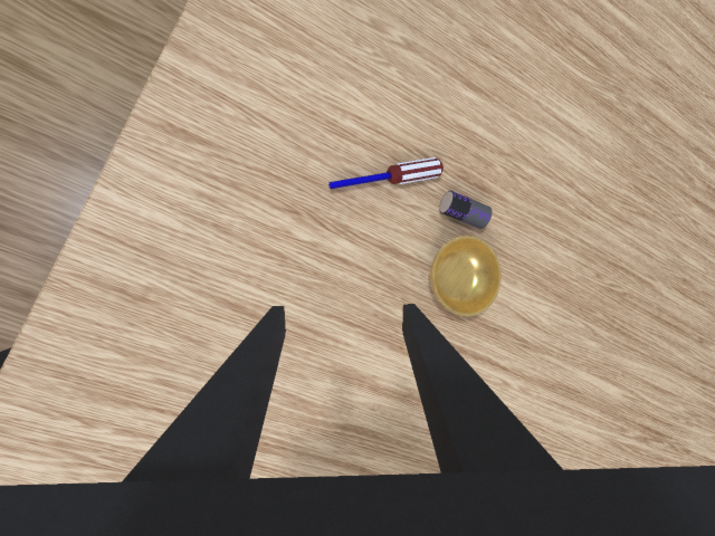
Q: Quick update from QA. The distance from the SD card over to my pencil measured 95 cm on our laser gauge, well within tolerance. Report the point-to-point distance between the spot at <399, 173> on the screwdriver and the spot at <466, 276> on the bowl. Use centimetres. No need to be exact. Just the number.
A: 14
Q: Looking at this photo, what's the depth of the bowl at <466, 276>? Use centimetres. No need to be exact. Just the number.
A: 48
